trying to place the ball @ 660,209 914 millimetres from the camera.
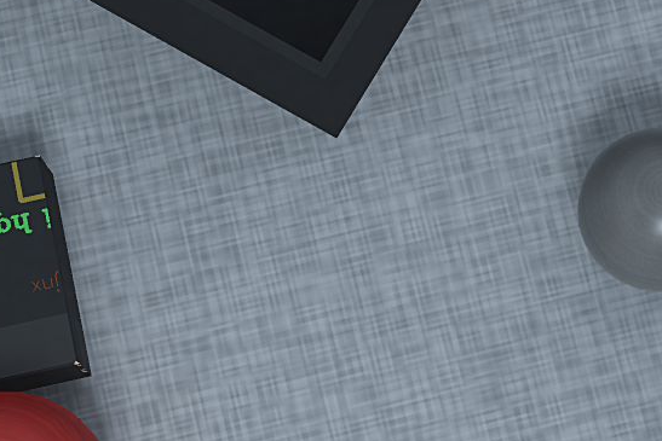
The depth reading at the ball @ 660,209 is 743 millimetres.
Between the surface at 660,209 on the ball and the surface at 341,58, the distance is 117 millimetres.
